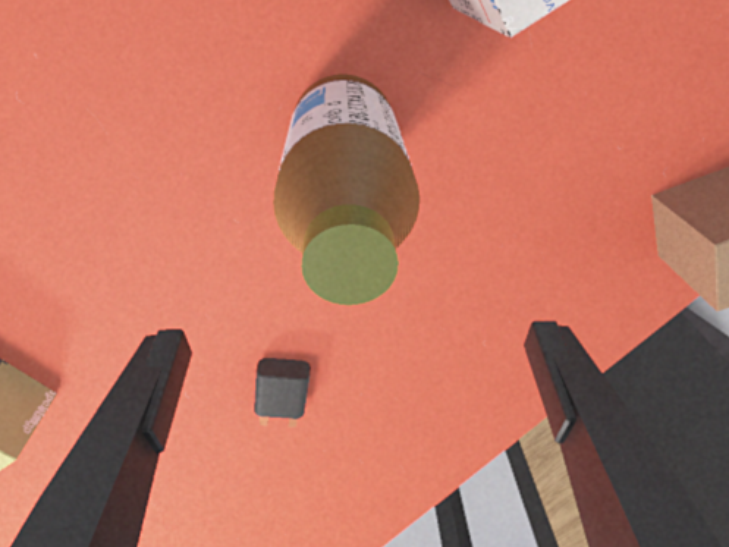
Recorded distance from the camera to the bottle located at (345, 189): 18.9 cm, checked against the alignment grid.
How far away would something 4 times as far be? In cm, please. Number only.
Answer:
75.6
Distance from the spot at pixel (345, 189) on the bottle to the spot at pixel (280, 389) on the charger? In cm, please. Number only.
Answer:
27.2
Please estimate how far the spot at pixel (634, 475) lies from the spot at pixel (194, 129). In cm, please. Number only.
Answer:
29.9
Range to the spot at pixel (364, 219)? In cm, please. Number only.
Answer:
17.5
